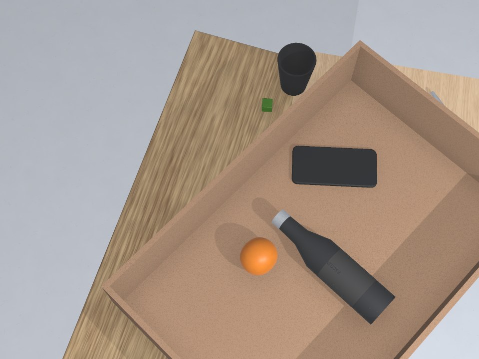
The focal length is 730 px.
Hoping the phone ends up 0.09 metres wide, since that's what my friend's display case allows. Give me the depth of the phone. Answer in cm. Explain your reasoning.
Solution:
Real size ≈ 7.1 cm
Edge pixels: (333, 185), (335, 147)
Size in the image = √((335 - 333)² + (185 - 147)²) = 38 px
Distance = focal length · real size / size in the image = 730 · 7.1 / 38 = 136.4 cm
